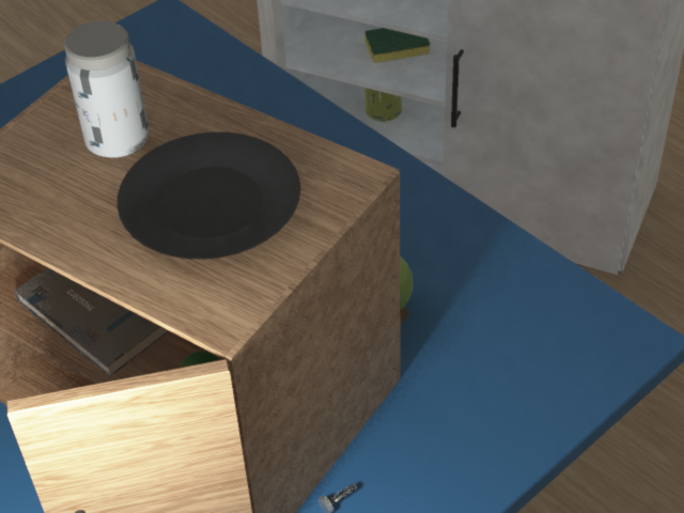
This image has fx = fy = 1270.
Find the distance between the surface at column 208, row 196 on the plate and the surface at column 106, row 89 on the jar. about 5.3 inches
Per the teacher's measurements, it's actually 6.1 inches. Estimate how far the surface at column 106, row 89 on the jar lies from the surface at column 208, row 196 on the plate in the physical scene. 6.1 inches
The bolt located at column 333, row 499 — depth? about 59.4 inches
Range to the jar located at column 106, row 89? about 52.6 inches
